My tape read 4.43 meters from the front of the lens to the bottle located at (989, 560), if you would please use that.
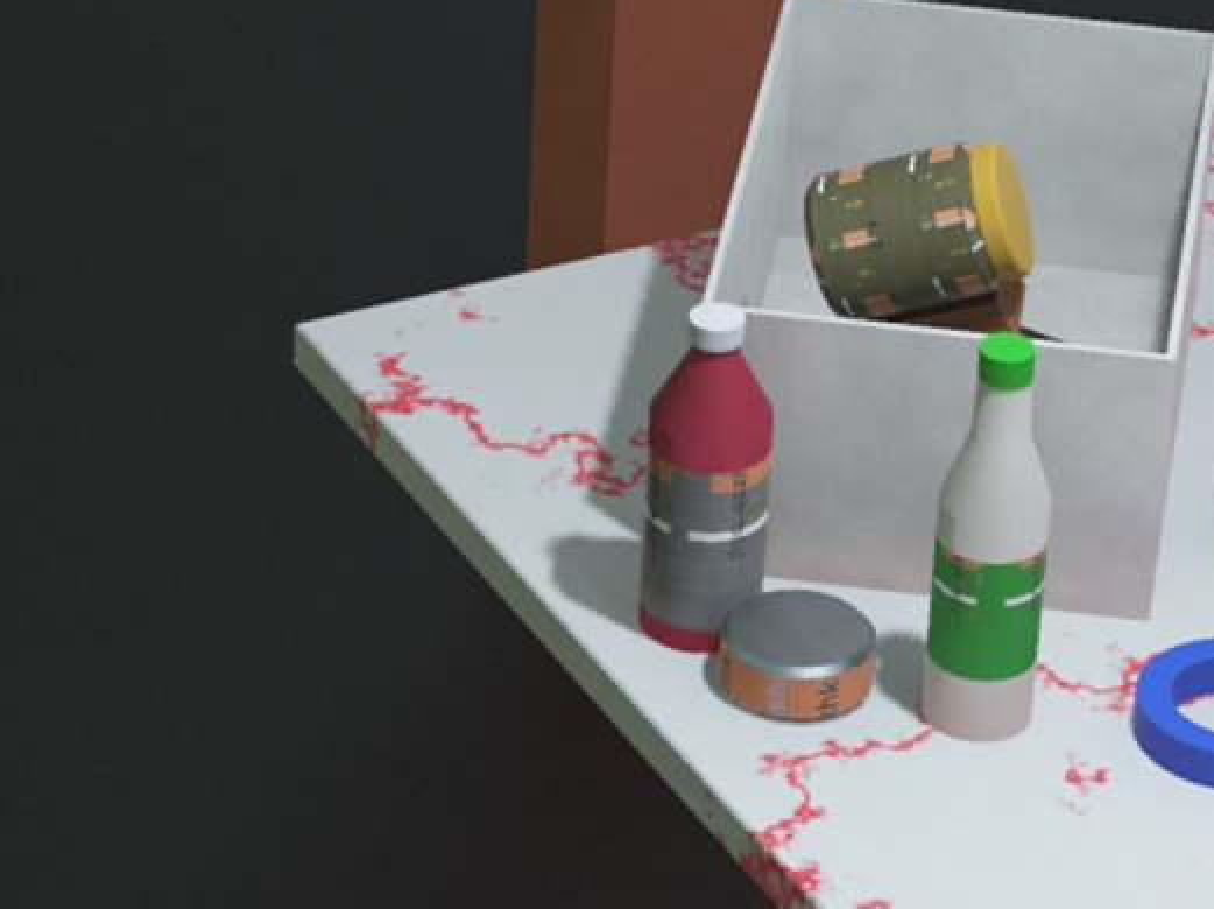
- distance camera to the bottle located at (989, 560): 4.43 meters.
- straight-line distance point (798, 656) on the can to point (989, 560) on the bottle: 0.16 meters.
